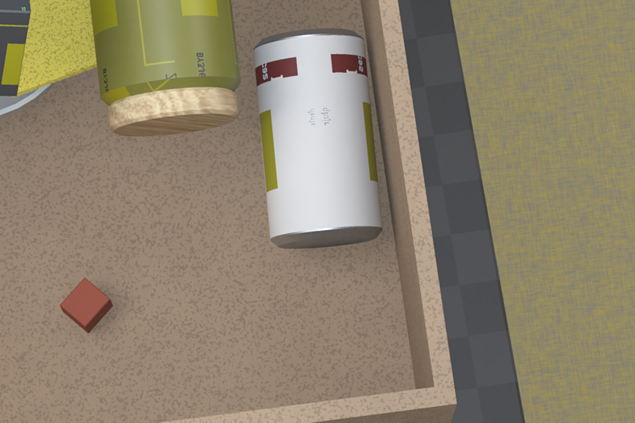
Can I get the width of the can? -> Somewhere near 0.07 m.
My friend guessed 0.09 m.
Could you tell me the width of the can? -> Roughly 0.07 m.
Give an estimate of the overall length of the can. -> Maybe 0.13 m.
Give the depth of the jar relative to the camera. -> It's roughly 1.31 m from the lens.
